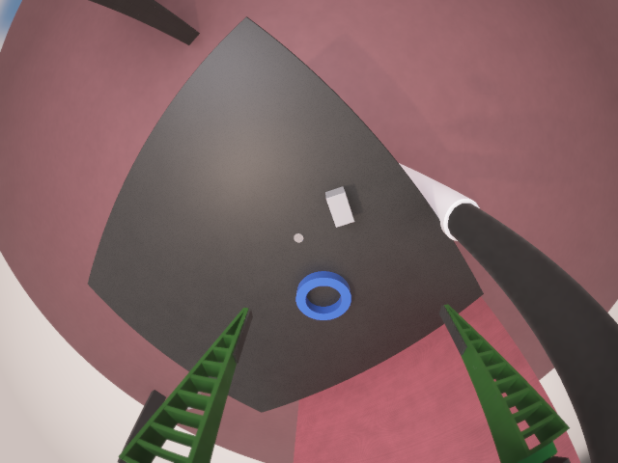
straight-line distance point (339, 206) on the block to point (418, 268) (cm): 23.7
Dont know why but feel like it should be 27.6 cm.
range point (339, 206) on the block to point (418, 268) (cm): 23.7
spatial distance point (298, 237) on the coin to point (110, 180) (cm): 161.2
